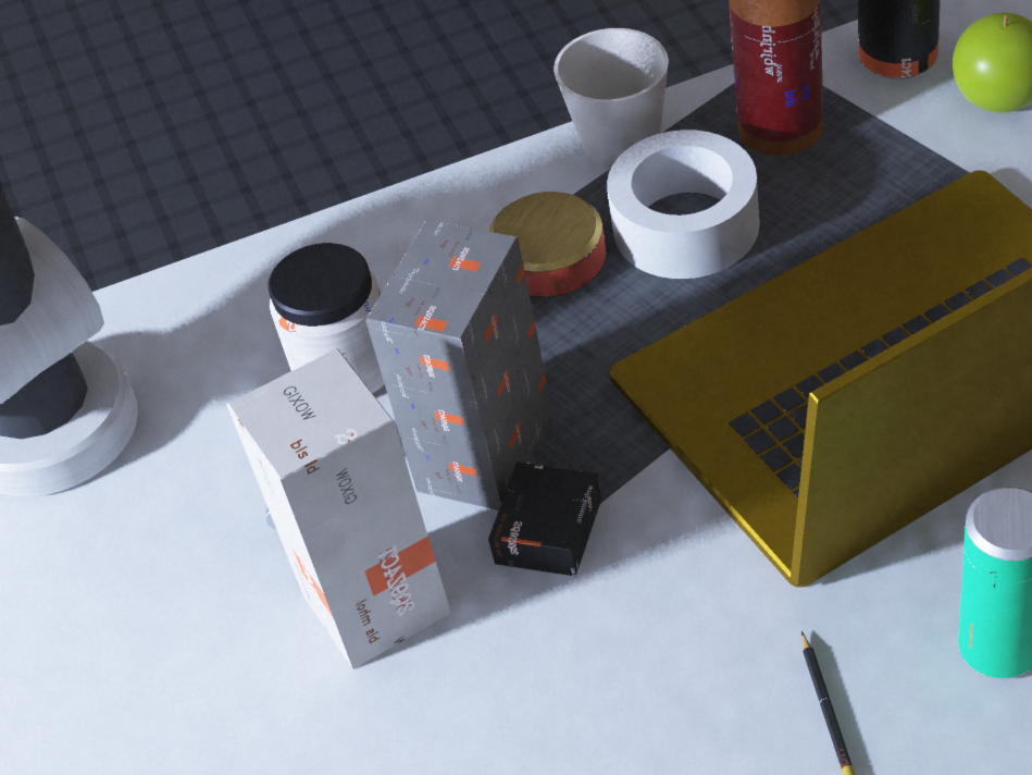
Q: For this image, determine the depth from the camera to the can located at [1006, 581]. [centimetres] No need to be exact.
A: 110 centimetres
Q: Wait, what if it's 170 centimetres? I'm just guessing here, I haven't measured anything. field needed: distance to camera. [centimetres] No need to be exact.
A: 110 centimetres
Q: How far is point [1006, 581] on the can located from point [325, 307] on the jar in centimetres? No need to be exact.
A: 50 centimetres
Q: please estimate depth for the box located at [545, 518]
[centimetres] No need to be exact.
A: 124 centimetres
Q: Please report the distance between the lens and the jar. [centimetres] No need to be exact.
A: 128 centimetres
